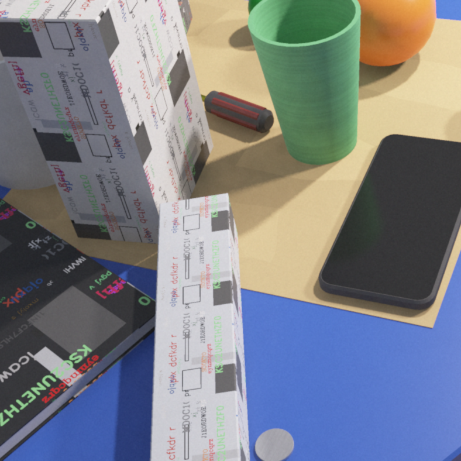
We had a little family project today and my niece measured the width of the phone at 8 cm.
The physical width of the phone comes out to 8 cm.
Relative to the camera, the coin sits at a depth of 52 cm.
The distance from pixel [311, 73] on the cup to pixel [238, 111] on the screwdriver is 12 cm.
